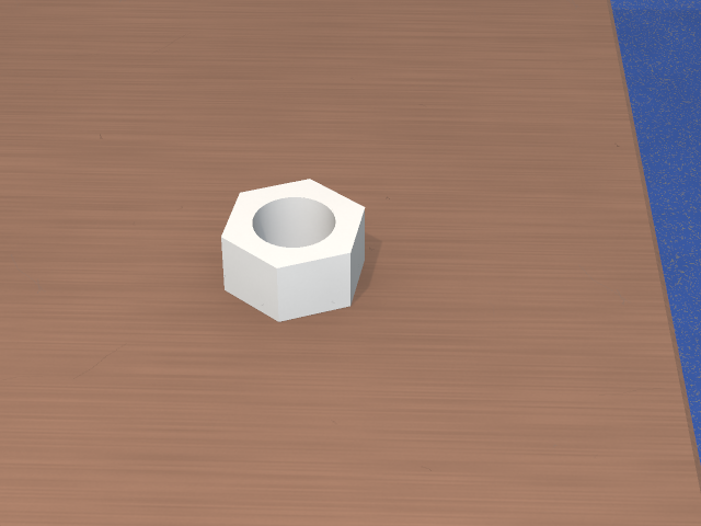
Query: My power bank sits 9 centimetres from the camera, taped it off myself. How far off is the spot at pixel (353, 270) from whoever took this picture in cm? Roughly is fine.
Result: 47 centimetres
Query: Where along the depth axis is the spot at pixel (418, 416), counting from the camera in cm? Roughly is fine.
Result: 44 centimetres
